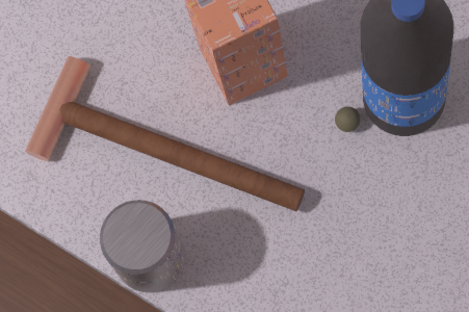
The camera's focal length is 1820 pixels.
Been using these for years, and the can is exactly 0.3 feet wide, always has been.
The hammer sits 8 feet from the camera.
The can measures 0.3 feet across.
